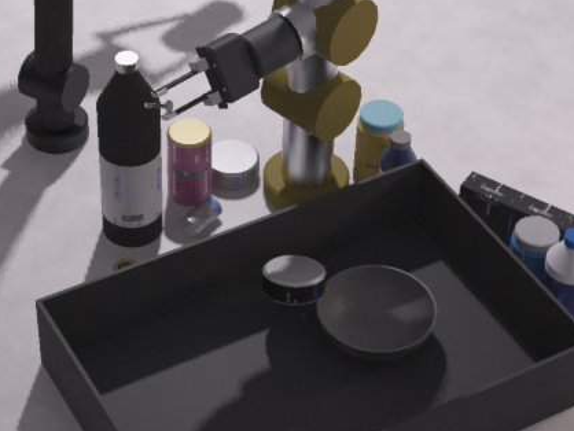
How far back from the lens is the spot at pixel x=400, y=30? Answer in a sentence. The distance between the lens and the spot at pixel x=400, y=30 is 2.79 m.
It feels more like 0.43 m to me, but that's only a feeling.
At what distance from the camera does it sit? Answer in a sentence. Measured from the camera, the spot at pixel x=400, y=30 is 2.79 m away.
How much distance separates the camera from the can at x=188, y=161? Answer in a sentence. The can at x=188, y=161 is at a depth of 2.39 m.
